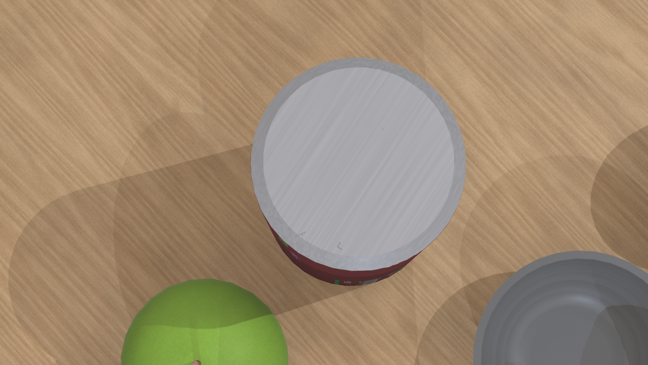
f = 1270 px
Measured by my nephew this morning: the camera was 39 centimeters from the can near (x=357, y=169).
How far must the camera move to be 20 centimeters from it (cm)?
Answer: 19 centimeters.
